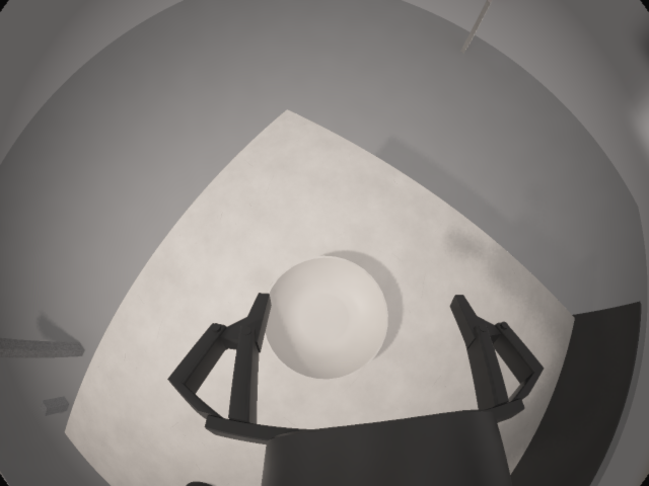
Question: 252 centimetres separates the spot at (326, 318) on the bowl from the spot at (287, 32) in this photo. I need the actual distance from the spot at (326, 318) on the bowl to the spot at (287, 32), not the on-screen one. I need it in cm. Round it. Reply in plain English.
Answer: It's 252 centimetres, as stated.

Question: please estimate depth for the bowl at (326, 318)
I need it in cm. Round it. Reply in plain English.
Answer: That's 37 centimetres.

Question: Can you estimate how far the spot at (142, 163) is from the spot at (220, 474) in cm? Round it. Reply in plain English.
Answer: I get 158 centimetres.

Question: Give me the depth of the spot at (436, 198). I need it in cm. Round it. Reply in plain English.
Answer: 45 centimetres.

